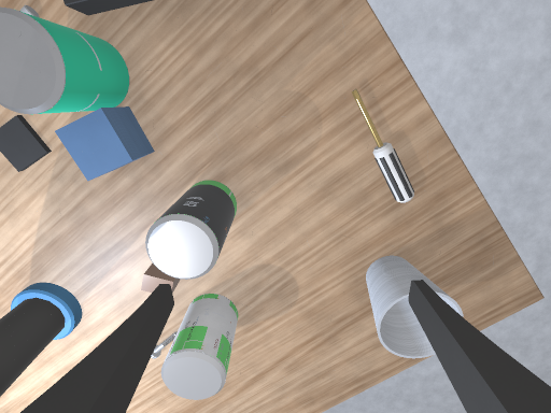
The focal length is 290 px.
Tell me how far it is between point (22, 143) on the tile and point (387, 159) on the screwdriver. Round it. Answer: 43 cm
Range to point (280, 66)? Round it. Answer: 32 cm
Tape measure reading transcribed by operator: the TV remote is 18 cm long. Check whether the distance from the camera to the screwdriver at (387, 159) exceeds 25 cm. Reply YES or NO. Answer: YES
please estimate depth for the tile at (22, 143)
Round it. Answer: 34 cm
